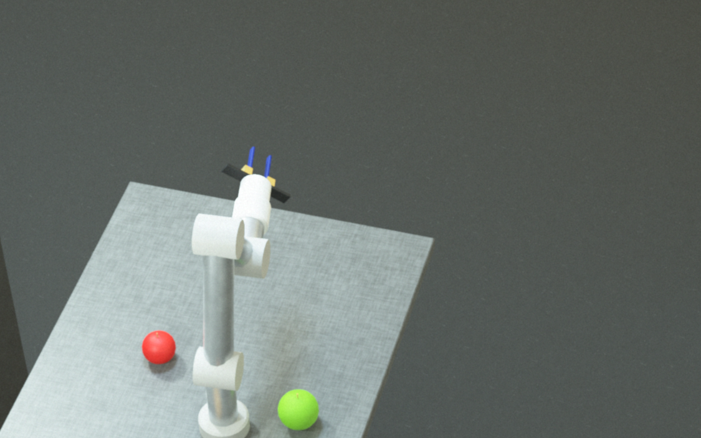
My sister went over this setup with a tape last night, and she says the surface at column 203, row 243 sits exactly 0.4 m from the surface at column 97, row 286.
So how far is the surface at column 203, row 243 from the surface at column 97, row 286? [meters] 0.4
